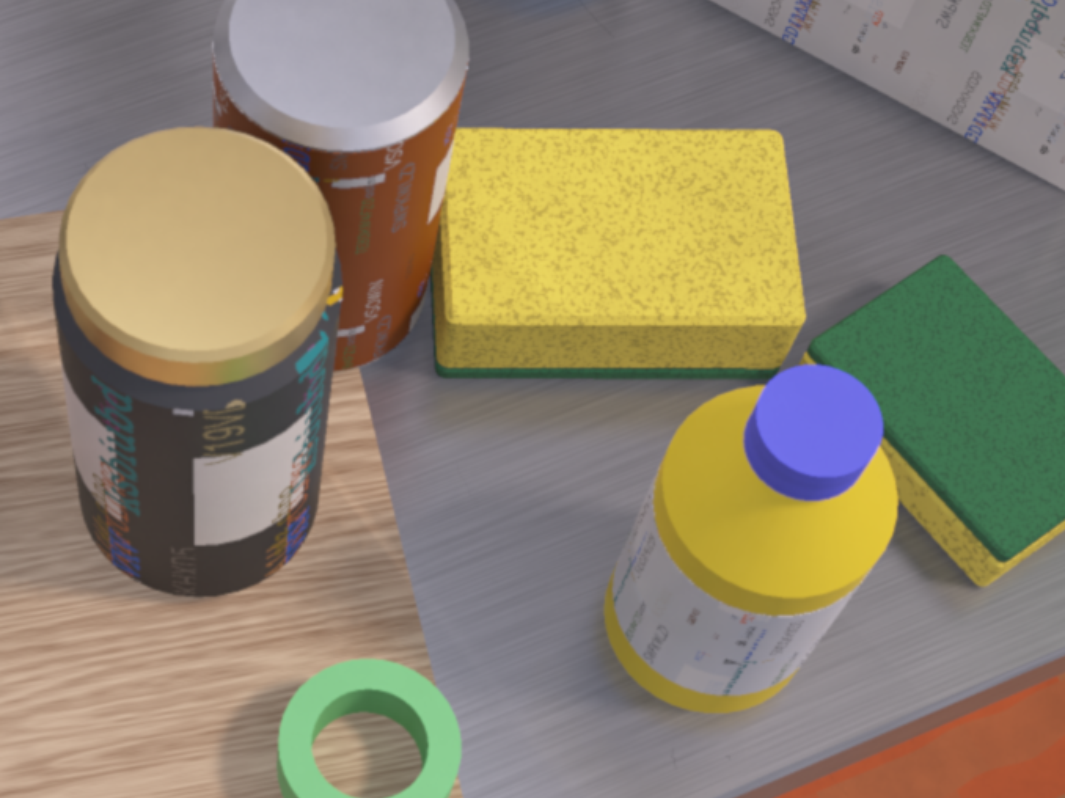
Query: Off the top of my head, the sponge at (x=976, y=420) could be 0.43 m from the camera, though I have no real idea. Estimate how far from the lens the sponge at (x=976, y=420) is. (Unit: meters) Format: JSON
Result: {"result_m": 0.603}
